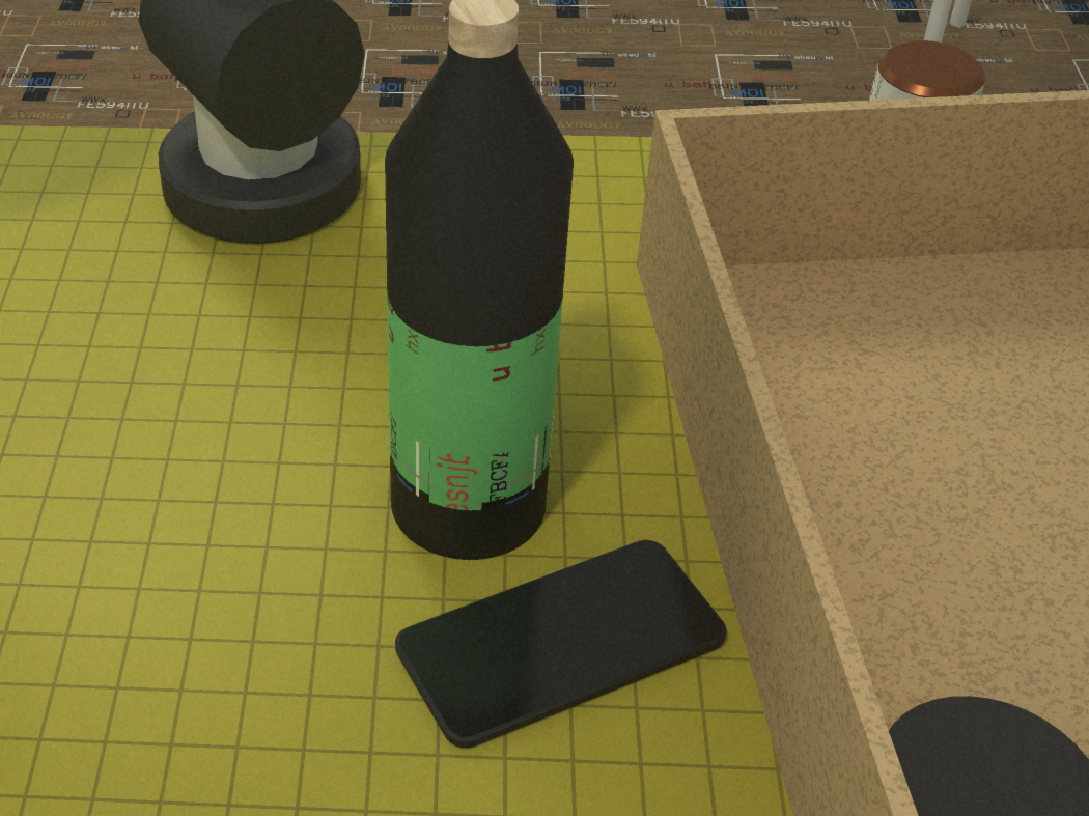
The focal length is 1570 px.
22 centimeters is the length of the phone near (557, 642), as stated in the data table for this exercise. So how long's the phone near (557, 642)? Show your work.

Physical span = 22.0 cm (as stated)
There's nothing to calculate: the length is 22.0 cm.
